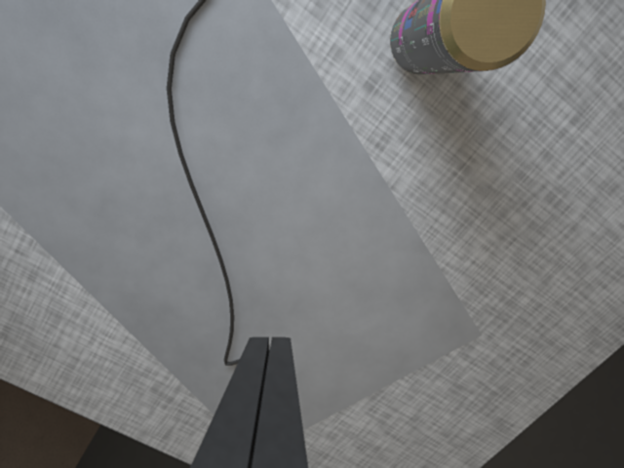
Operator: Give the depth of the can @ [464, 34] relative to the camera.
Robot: I'd estimate 0.199 m.
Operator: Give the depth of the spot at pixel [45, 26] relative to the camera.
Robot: Roughly 0.312 m.
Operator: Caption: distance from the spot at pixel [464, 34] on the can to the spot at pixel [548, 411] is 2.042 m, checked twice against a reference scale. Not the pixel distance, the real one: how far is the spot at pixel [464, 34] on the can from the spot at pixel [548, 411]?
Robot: 2.042 m, as you mentioned.
